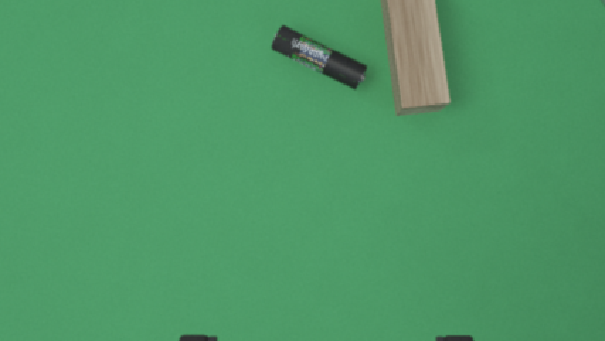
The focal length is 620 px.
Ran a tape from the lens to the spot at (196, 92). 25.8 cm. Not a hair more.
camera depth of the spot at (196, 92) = 25.8 cm.
